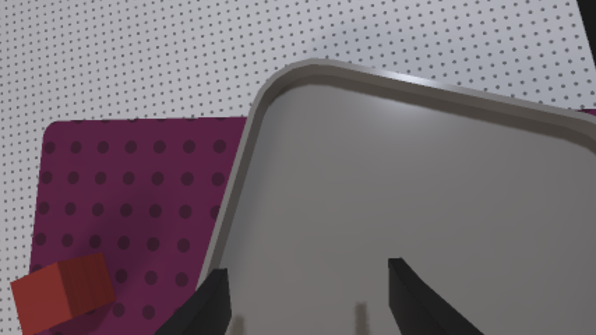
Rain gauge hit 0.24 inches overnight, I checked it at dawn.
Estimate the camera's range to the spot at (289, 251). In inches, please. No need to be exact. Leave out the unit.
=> 9
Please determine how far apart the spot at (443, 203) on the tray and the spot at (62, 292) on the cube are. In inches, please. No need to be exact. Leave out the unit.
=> 11
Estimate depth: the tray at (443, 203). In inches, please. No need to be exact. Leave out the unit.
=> 8
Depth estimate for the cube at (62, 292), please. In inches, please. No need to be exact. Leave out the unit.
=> 9
